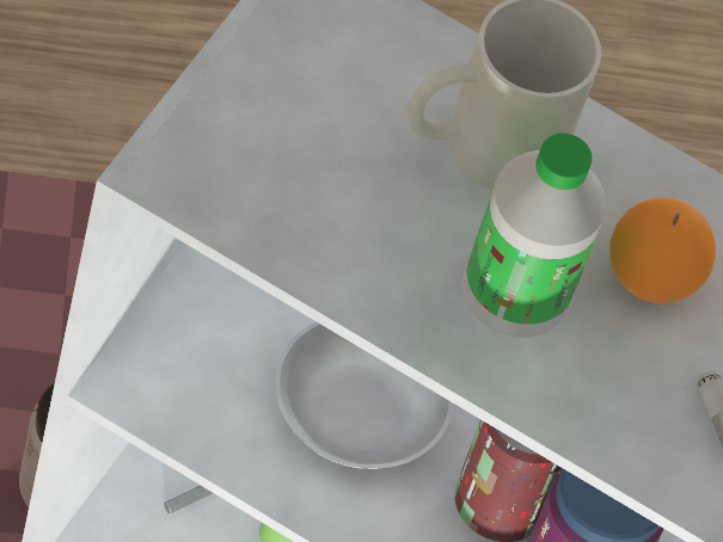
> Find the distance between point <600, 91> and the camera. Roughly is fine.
Looks like 4.5 metres.
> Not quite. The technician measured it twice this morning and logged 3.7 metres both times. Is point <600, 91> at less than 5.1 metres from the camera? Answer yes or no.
Yes.
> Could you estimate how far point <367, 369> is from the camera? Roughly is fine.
2.3 metres.
